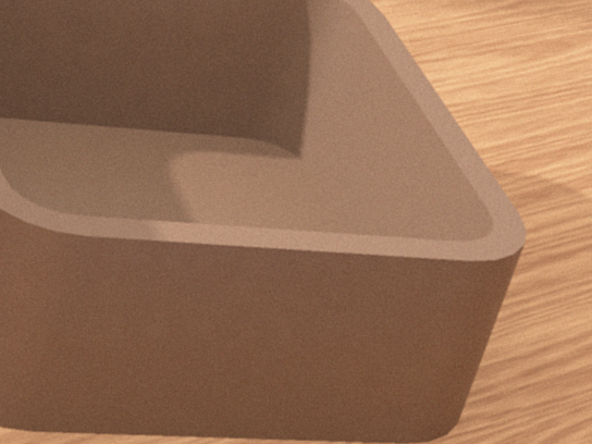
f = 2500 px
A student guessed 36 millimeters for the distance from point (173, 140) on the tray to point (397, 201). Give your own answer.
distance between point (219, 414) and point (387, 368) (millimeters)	36
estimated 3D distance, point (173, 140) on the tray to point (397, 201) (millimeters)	69
